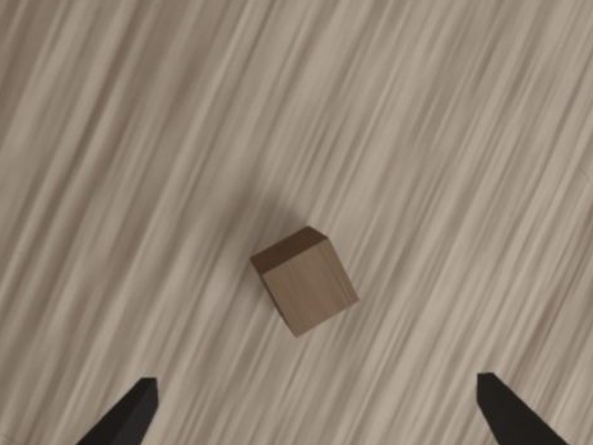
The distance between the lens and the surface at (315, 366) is 26 cm.
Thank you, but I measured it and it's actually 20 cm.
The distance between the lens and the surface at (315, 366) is 20 cm.
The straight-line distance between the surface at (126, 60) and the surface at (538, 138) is 15 cm.
